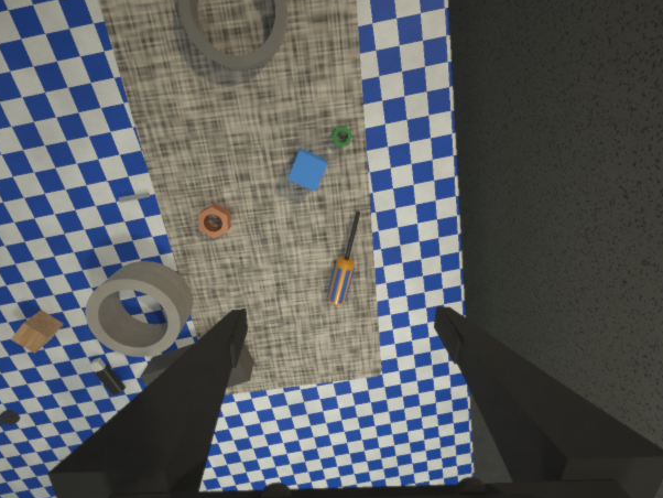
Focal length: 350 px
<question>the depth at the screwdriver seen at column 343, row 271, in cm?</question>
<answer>41.7 centimetres</answer>
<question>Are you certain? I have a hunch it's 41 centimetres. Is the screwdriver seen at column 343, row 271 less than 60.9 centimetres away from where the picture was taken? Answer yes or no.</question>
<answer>Yes</answer>
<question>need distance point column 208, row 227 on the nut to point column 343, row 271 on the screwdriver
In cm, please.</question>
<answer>16.3 centimetres</answer>
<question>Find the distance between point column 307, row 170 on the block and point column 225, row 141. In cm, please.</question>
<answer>9.7 centimetres</answer>
